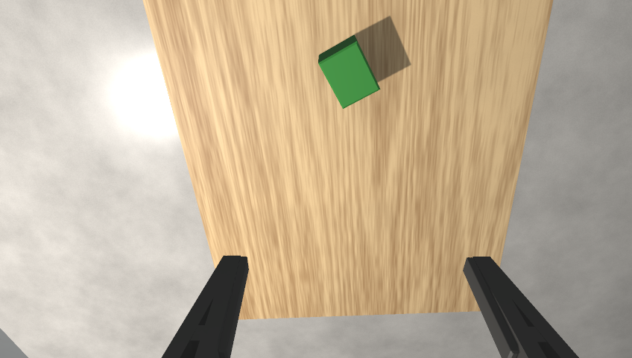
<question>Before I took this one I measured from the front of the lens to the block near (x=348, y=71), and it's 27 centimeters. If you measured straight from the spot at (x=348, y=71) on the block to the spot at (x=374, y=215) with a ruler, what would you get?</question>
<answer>Approximately 15.3 centimeters</answer>
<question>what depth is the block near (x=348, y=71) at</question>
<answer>27 centimeters</answer>
